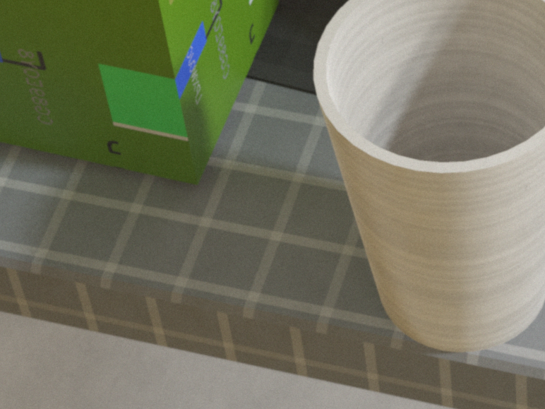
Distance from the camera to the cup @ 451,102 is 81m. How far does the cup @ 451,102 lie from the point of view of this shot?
Roughly 0.59m. The 81m figure must have the wrong number or unit.

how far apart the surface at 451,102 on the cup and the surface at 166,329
~0.107m.

